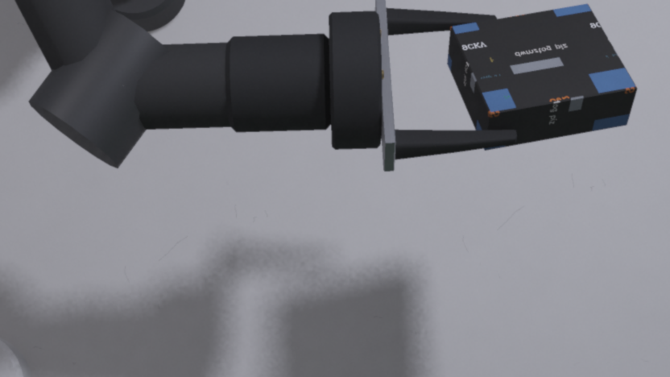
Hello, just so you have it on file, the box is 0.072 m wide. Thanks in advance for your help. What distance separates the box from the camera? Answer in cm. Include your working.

True size = 7.2 cm (your figure)
Endpoints: (459, 90), (621, 61)
Apparent size = √((621 − 459)² + (90 − 61)²) = 165 px
Focal length ≈ 1040 px
Distance = focal length × true size / apparent size = 1040 × 7.2 / 165 = 45.4 cm
